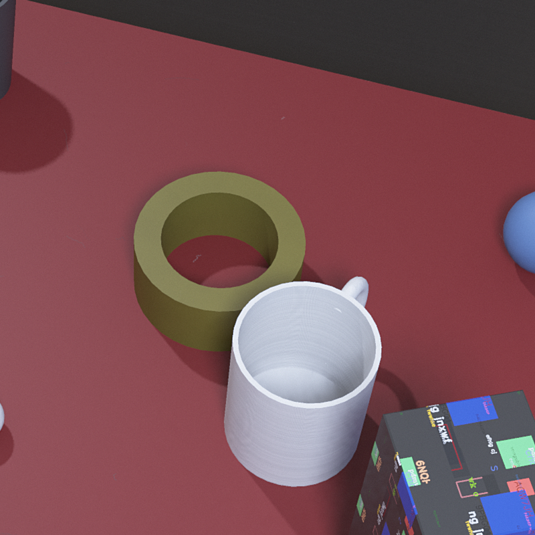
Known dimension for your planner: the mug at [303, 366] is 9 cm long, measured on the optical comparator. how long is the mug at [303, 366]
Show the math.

Physical size ≈ 9.0 cm (as stated)
No estimate is needed, so the answer is 9.0 cm.
